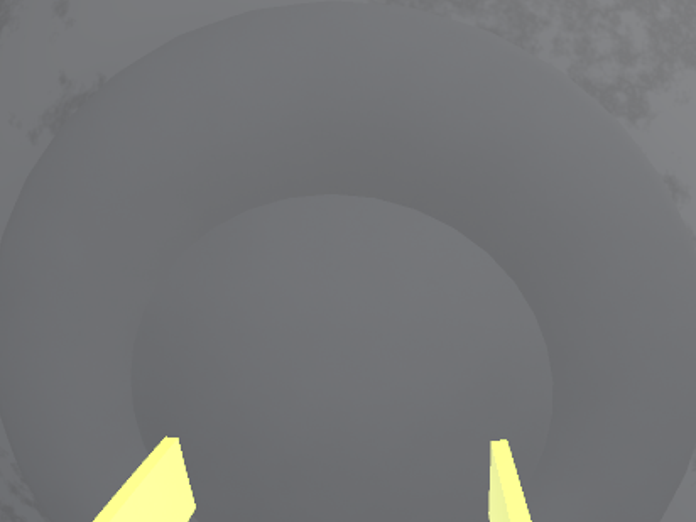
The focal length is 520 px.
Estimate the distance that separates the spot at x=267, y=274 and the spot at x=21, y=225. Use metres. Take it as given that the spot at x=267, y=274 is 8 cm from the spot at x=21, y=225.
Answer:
0.08 m
